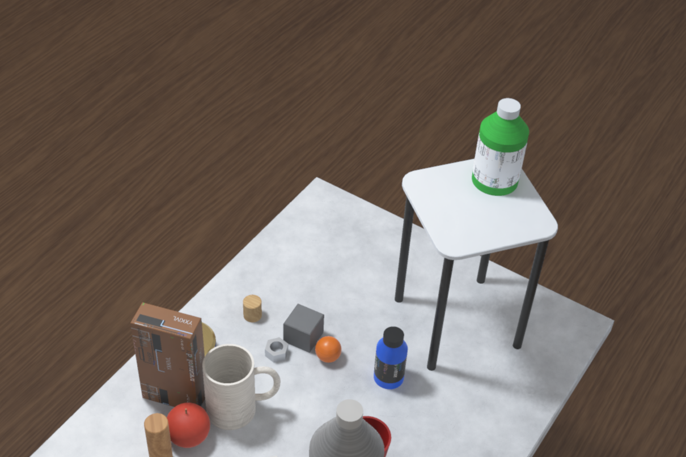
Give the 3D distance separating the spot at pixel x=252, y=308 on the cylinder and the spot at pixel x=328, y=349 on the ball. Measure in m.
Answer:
0.14
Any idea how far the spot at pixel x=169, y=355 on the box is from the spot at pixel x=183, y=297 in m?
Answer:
1.07
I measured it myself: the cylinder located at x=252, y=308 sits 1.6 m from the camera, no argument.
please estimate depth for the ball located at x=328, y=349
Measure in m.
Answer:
1.55
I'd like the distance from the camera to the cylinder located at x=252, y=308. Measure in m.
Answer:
1.6
